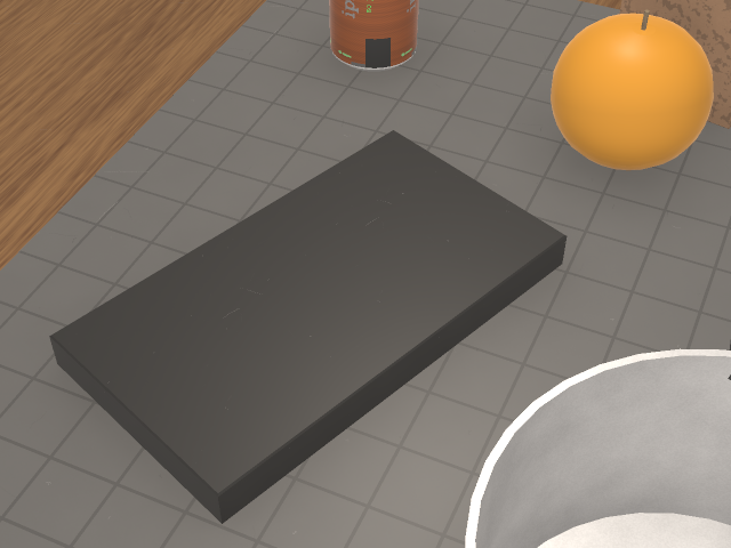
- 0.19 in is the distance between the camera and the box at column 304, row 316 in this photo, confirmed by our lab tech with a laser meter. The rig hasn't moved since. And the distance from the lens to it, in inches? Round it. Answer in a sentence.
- Roughly 20 in. The 0.19 in figure must have the wrong number or unit.
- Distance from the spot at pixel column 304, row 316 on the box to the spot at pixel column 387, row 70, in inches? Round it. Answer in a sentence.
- That's roughly 9 in.
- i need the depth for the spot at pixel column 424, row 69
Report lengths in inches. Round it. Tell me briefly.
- Roughly 27 in from the viewpoint.
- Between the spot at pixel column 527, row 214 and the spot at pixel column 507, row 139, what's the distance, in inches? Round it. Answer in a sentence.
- I'd say 3 in.
